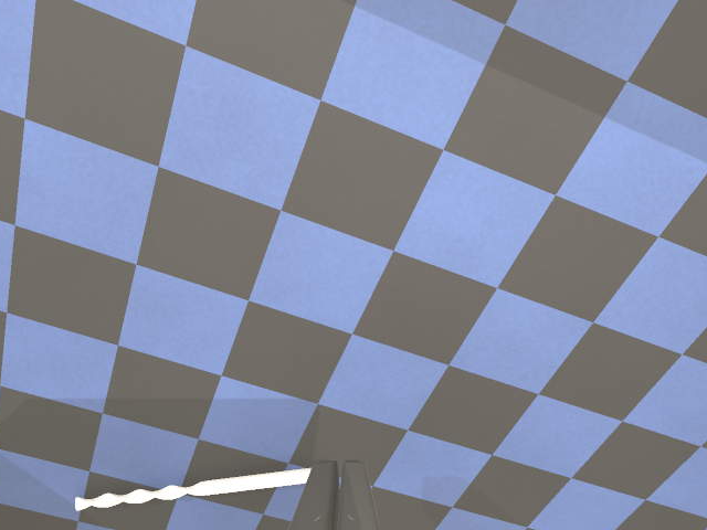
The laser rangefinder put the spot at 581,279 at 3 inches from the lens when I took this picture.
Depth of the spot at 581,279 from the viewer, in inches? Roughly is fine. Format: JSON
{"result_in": 3}
